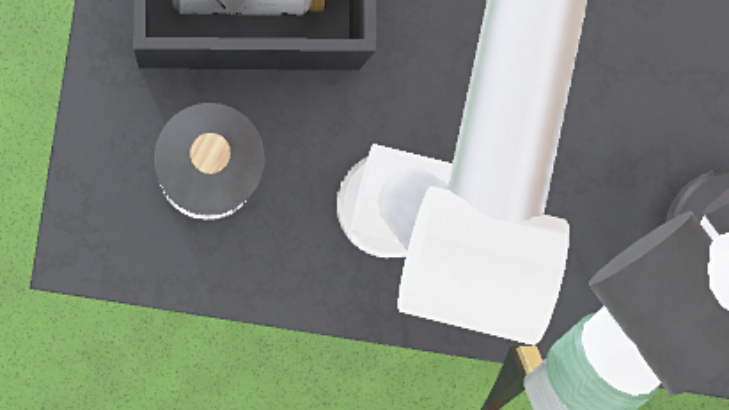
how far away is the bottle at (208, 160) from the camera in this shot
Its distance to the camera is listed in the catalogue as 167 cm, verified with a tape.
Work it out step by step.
Depth = 167.0 cm (given)
There's nothing to calculate: the depth is 167.0 cm.
